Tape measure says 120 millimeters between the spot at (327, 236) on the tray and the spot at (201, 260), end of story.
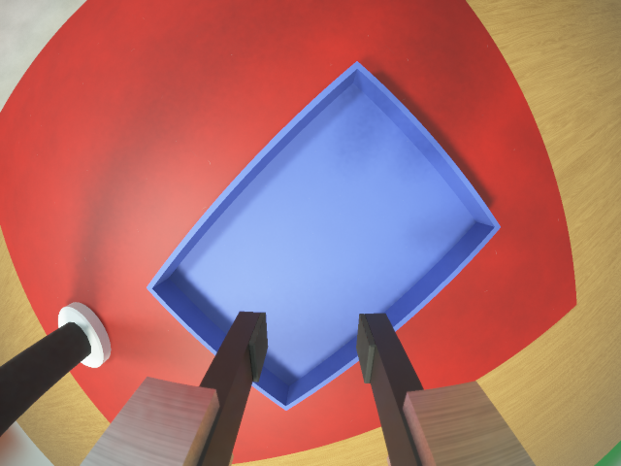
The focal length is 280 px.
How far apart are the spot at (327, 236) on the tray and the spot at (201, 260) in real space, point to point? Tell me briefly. Straight line: 120 millimeters.
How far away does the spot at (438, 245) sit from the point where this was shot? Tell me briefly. That's 236 millimeters.
